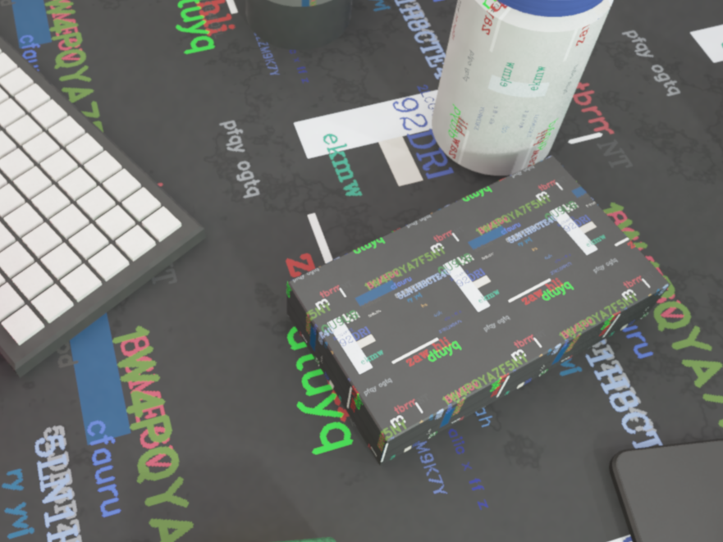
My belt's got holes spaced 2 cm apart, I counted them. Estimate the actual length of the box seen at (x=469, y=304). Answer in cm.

18 cm

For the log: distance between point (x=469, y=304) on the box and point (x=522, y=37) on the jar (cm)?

13.9 cm

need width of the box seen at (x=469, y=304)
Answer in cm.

10.3 cm

